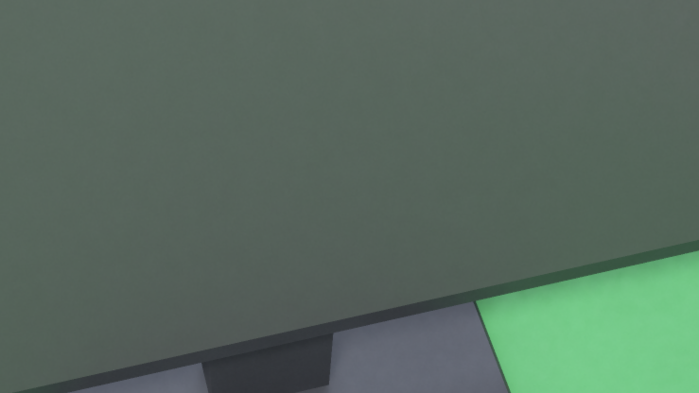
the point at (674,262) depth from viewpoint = 68.8 cm
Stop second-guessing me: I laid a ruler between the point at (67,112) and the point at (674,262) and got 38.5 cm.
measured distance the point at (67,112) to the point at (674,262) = 38.5 cm
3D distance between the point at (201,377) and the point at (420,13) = 27.2 cm
